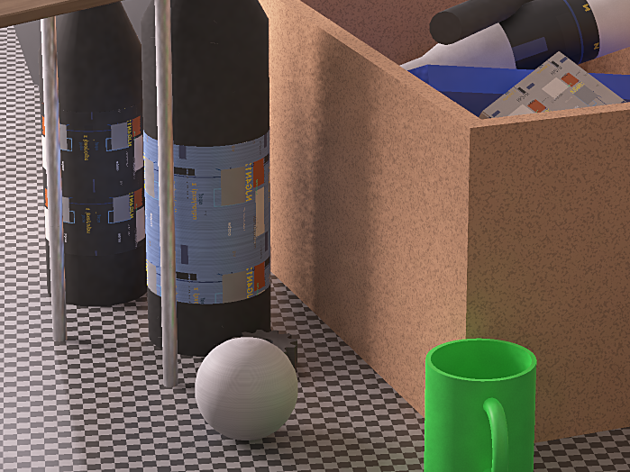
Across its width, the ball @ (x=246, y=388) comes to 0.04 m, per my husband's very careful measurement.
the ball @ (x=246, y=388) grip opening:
0.04 m
